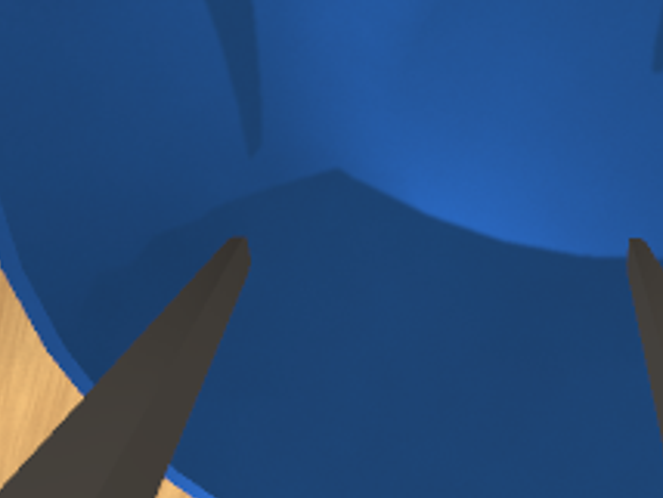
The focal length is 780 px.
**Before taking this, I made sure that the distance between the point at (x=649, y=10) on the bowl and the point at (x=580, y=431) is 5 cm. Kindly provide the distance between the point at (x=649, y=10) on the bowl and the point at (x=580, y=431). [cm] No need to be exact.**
The stated value is 5 cm.

